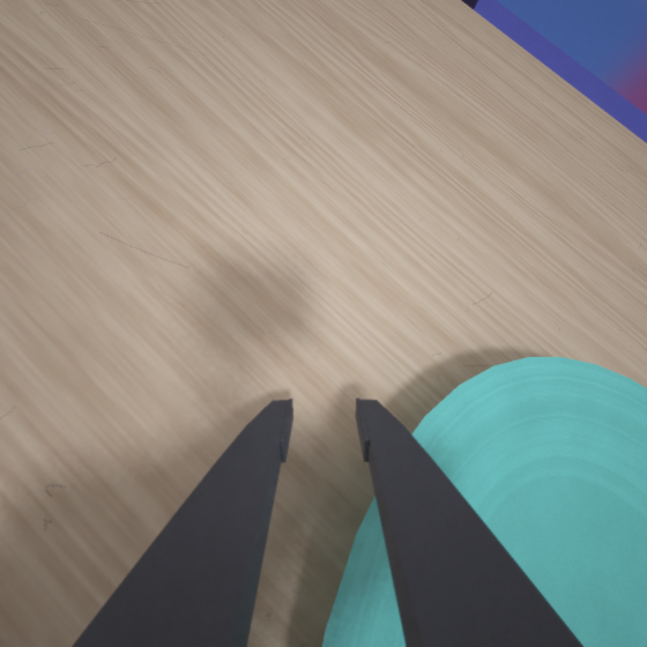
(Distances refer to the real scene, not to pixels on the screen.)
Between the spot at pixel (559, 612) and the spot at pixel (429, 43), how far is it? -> About 41.3 centimetres.
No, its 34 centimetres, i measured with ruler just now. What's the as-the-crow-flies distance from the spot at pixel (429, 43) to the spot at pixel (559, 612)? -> 34 centimetres.
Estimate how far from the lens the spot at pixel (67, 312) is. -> About 6.9 centimetres.
